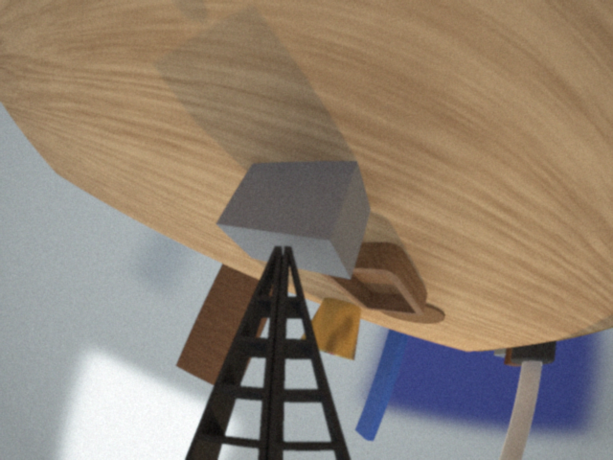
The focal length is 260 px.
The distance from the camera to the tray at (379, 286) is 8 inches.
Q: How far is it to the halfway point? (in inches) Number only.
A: 4
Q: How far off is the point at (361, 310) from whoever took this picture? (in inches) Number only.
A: 12.1
